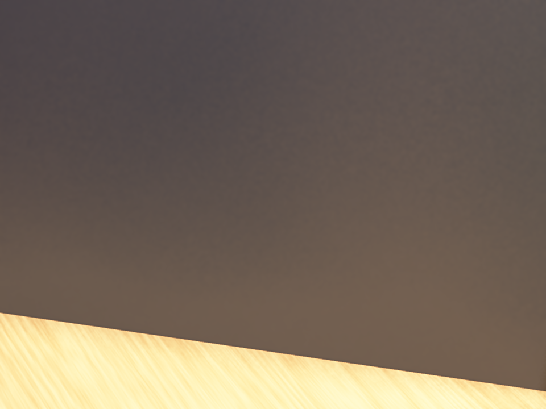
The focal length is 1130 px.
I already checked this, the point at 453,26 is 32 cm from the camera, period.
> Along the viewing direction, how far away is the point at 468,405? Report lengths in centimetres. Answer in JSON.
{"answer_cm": 38.8}
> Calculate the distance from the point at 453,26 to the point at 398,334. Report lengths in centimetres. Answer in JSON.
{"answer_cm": 12}
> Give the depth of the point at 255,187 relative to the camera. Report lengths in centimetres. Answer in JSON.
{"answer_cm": 36.8}
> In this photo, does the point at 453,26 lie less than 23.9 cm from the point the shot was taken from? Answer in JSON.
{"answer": false}
